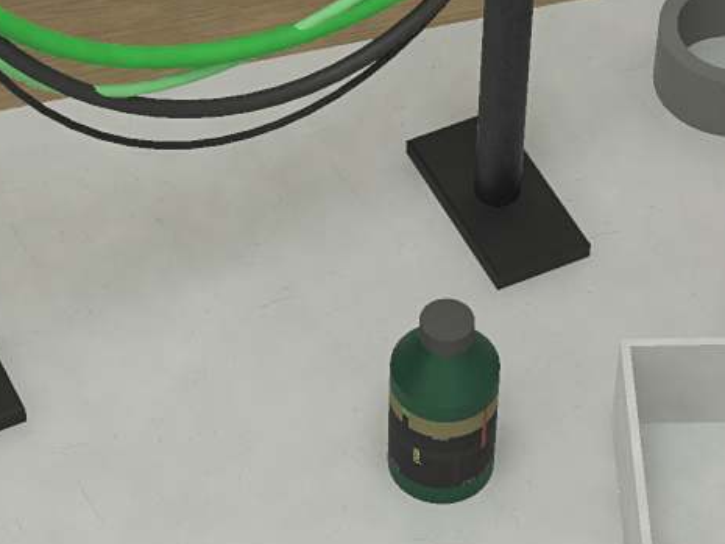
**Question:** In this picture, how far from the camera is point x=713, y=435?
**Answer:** 182 centimetres

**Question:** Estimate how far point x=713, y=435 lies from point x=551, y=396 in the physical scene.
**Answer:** 10 centimetres

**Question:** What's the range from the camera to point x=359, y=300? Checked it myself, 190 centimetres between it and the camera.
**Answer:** 190 centimetres

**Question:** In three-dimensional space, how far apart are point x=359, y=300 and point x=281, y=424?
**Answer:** 10 centimetres

